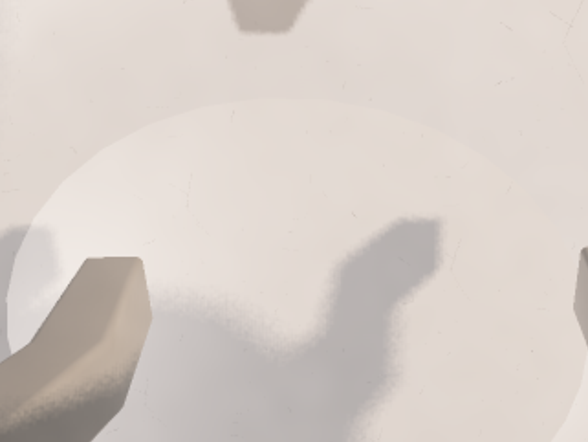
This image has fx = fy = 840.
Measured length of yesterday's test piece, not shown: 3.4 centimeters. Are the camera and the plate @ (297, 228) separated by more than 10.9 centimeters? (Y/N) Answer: Y
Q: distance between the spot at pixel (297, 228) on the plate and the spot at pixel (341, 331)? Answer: 2.6 centimeters
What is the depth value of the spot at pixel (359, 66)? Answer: 14 centimeters
